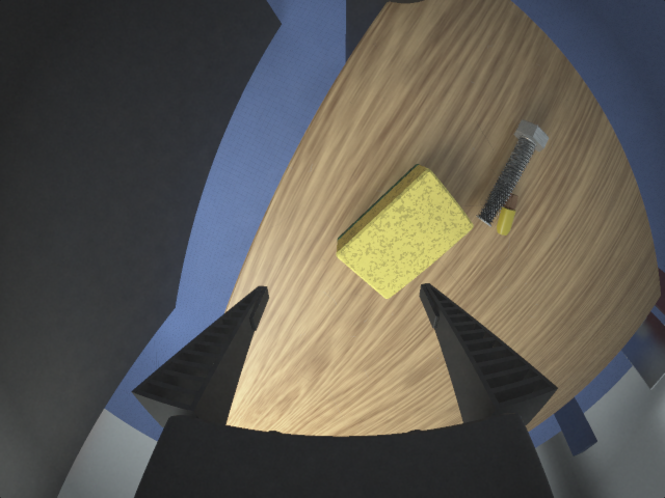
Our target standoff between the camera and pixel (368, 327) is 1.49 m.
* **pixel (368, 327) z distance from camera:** 0.298 m
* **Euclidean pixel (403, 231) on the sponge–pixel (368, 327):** 0.143 m
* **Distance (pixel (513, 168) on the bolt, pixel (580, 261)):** 0.216 m
